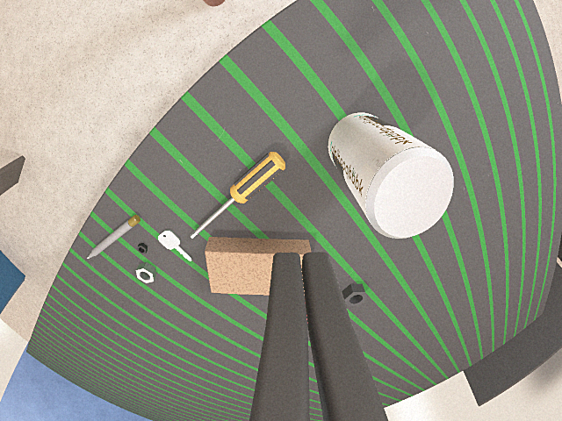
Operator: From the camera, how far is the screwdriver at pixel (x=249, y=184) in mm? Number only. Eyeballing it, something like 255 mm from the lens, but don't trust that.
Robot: 246
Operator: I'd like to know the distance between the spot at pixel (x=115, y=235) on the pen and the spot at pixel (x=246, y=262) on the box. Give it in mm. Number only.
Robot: 174
